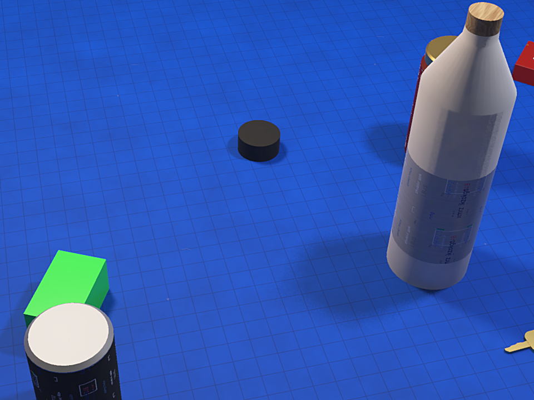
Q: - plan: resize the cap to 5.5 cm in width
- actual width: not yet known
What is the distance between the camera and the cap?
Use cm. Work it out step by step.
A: True size ~ 5.0 cm
Endpoints: (238, 141), (279, 141)
Size in the image = 279 - 238 = 41 px
Focal length ~ 890 px
Depth = focal length * true size / size in the image = 890 * 5.0 / 41 = 108.5 cm
